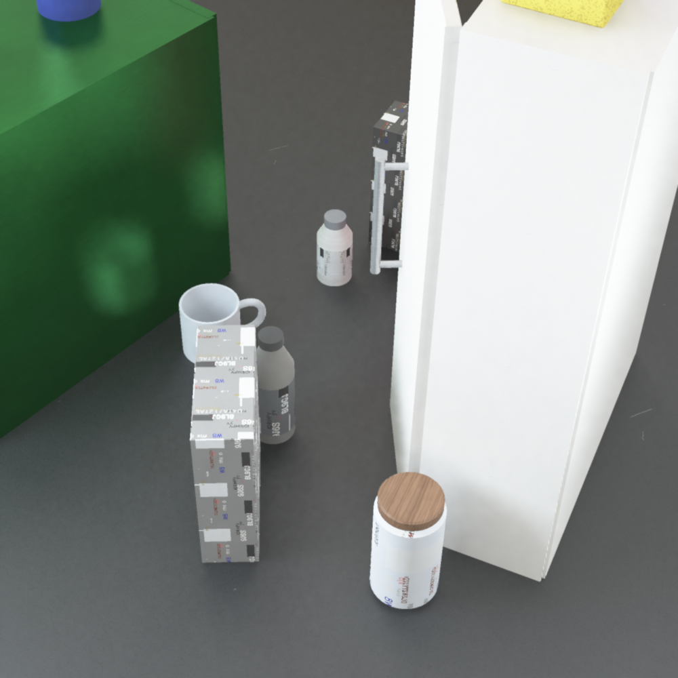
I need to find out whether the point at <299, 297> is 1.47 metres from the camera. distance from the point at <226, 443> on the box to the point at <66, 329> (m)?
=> 0.37 metres
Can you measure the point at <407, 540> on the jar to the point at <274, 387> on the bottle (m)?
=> 0.29 metres
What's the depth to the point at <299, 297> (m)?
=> 1.77 metres
